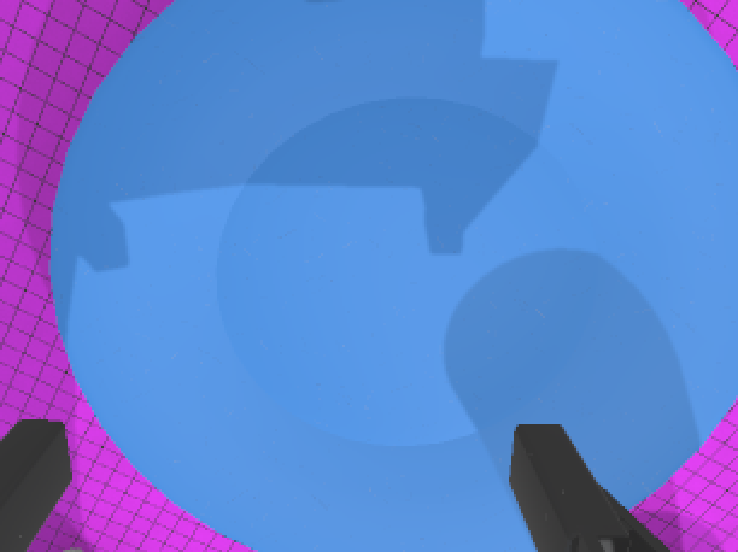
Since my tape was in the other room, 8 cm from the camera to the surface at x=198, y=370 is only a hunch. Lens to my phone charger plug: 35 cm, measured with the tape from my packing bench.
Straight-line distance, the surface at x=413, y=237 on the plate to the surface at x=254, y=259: 6 cm.
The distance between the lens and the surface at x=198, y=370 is 21 cm.
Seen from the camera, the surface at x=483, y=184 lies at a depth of 19 cm.
